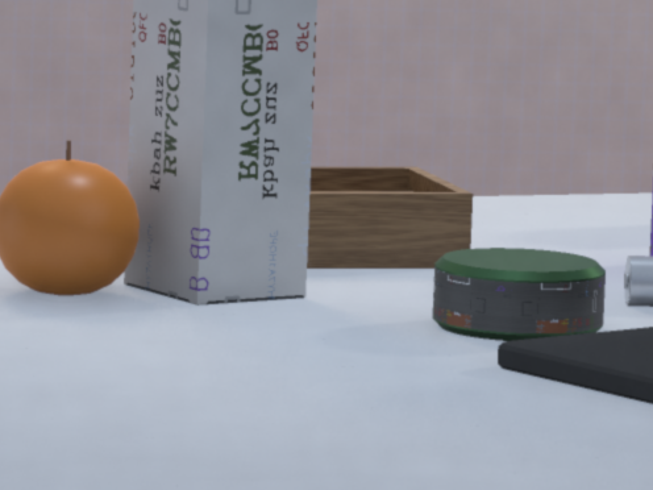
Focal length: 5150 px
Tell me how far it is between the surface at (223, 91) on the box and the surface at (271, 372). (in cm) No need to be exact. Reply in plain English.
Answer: Straight-line distance, the surface at (223, 91) on the box to the surface at (271, 372): 22cm.
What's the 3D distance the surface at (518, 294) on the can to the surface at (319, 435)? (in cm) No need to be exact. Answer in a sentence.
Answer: A string stretched from the surface at (518, 294) on the can to the surface at (319, 435) would measure 29cm.
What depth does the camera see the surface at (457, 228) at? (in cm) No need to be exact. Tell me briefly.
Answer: The camera is separated from the surface at (457, 228) by 276cm.
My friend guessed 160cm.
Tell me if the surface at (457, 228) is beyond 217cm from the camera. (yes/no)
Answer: yes
